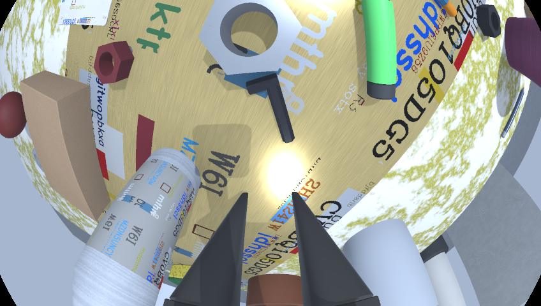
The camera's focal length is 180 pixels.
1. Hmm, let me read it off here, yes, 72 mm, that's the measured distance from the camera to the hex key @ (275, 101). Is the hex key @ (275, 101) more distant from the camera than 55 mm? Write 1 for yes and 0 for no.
1
